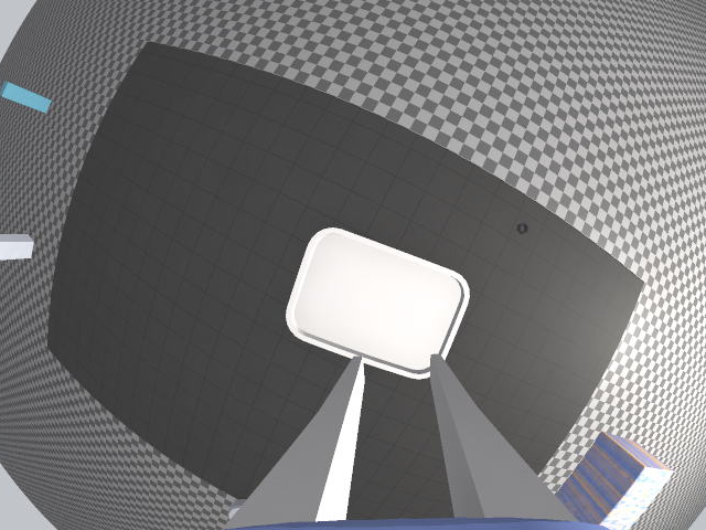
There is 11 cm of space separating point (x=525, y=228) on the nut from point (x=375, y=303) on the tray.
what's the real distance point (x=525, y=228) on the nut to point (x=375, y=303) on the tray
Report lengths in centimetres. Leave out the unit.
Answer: 11
